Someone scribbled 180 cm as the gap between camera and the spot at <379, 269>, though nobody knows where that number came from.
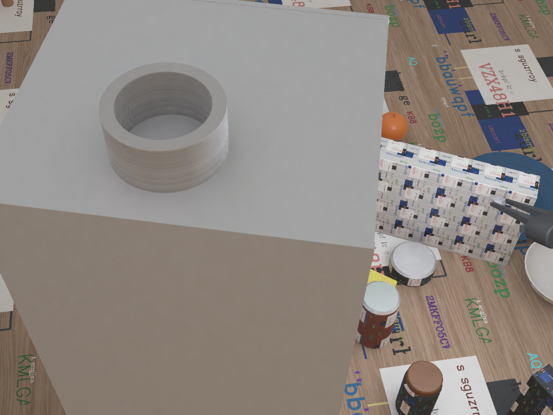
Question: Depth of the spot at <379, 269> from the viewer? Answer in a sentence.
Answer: The camera sees the spot at <379, 269> at a depth of 142.4 cm.

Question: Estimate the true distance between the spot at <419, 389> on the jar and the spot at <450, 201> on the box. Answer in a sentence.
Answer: Taking depth into account, the spot at <419, 389> on the jar and the spot at <450, 201> on the box are 36 cm apart.

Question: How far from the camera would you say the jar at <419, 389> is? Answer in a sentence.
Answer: In camera coordinates, the jar at <419, 389> has a depth of 115.2 cm.

